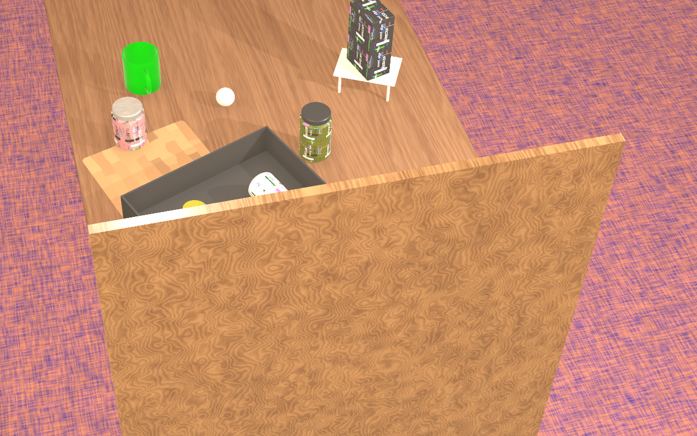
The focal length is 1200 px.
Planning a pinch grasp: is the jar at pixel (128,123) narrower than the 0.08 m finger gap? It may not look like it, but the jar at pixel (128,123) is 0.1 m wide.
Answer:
no
